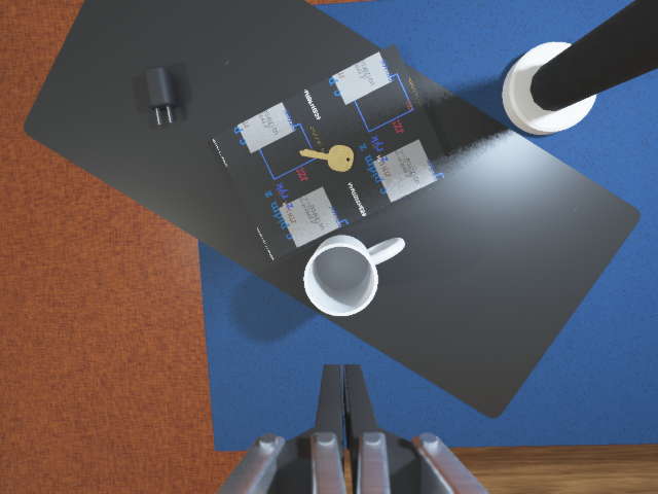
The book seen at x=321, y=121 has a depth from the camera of 42.2 cm.
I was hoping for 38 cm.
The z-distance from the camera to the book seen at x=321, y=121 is 42.2 cm.
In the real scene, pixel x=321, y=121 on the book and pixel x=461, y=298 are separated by 25.5 cm, point to point.
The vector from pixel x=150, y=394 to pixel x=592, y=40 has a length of 144.3 cm.
